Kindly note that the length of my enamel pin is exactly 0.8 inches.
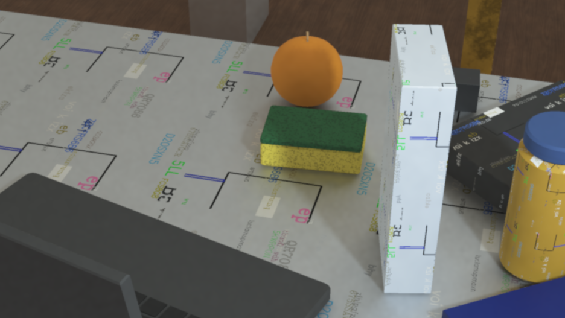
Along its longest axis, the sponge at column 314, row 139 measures 3.8 inches.
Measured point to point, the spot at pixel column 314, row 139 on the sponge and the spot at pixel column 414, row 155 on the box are 8.5 inches apart.
